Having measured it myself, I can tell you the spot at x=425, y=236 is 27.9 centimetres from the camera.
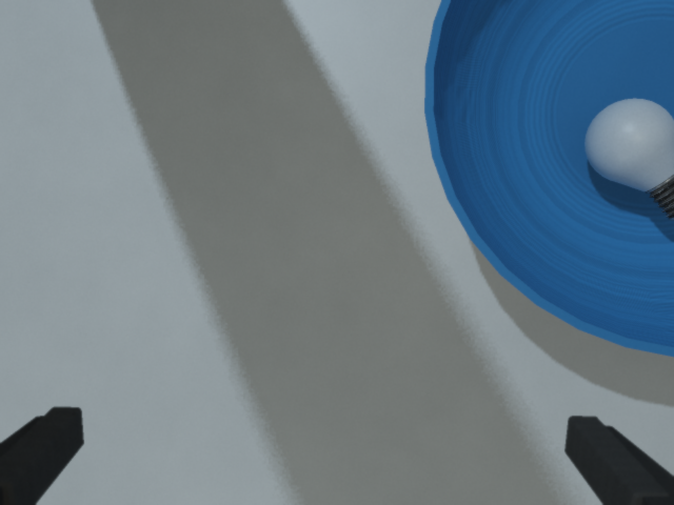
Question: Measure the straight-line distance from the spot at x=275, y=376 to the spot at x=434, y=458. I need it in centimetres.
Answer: 8.7 centimetres

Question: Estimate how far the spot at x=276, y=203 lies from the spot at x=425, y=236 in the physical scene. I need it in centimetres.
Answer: Straight line: 7.6 centimetres.

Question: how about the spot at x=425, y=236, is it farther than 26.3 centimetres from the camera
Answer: Yes.

